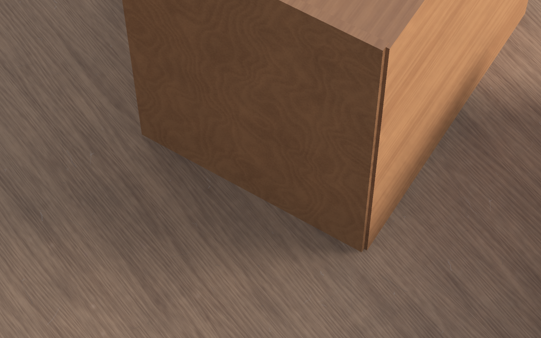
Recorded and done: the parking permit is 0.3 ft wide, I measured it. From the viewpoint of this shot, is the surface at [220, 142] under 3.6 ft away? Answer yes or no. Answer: No
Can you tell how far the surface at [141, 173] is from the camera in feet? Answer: ~4.9 ft
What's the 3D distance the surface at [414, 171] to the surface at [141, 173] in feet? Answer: ~0.9 ft
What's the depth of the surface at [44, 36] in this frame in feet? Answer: ~5.2 ft
